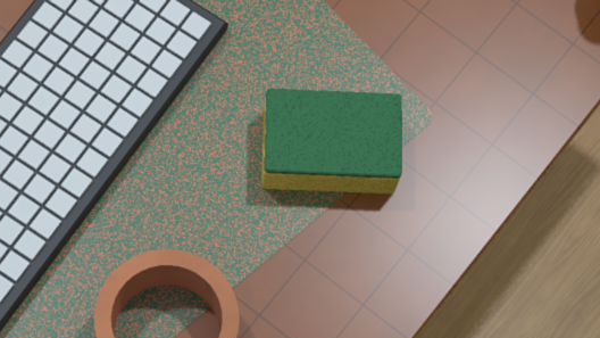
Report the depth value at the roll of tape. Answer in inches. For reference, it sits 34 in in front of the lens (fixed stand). 34 in
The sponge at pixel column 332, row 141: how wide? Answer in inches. 3.2 in
